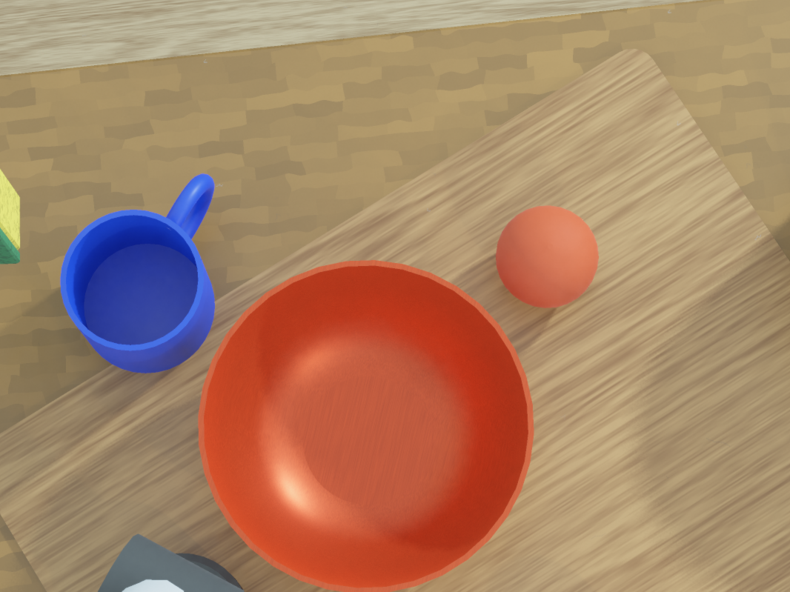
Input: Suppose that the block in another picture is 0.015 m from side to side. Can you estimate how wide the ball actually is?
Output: Looks like 0.06 m.
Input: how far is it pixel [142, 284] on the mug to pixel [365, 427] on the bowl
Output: About 0.15 m apart.
